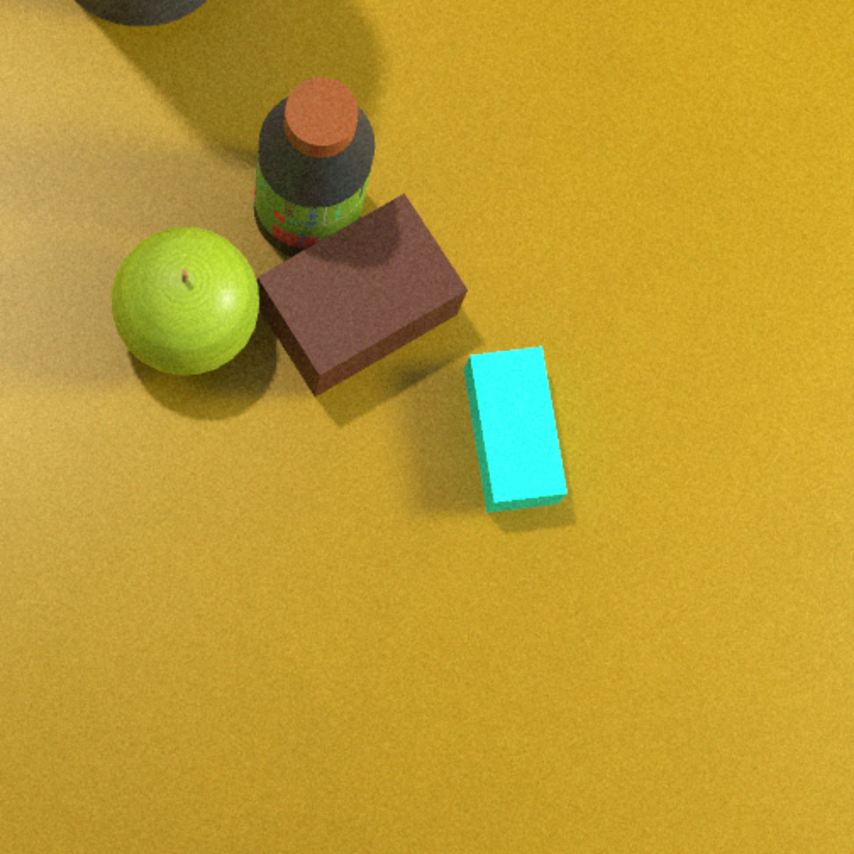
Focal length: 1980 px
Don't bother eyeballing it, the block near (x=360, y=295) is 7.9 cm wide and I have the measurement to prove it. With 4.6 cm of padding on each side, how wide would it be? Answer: 17.1 cm.
